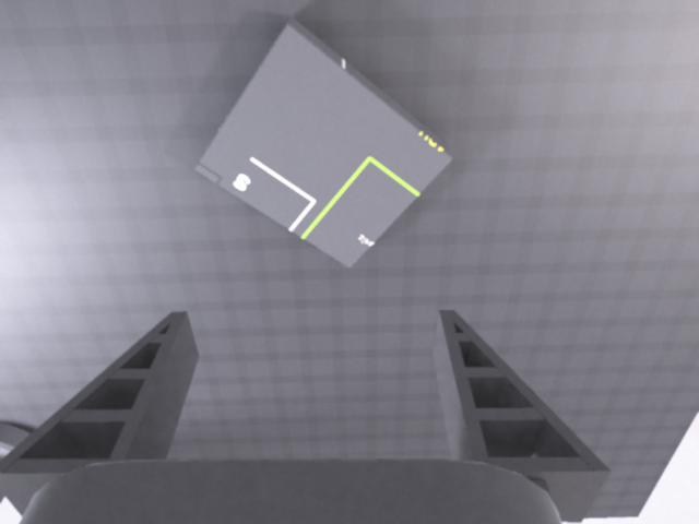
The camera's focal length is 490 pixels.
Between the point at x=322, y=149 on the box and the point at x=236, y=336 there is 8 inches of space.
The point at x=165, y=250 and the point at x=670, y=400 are 20 inches apart.
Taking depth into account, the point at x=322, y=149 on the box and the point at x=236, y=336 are 8 inches apart.
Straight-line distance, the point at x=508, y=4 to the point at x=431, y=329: 10 inches.
